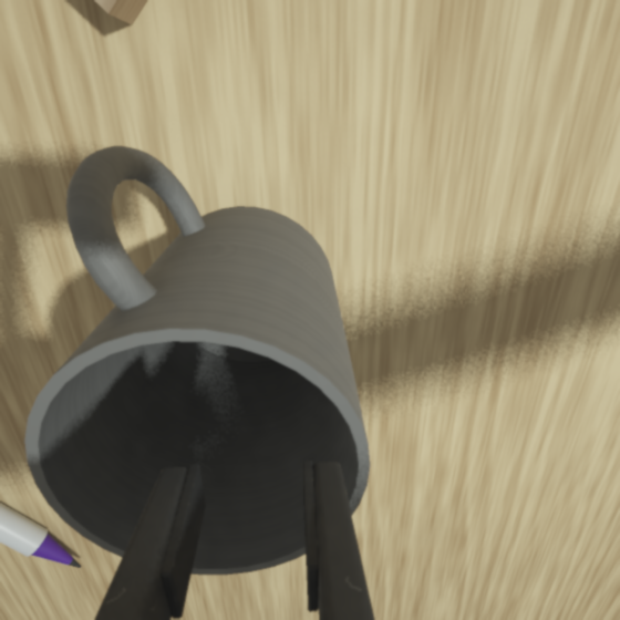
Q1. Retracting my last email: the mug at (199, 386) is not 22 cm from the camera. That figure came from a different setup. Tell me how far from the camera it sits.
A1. 19.2 cm

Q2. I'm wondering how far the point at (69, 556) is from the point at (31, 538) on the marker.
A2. 3.1 cm

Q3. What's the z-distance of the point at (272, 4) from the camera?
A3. 15.5 cm

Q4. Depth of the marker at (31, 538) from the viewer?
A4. 26.9 cm

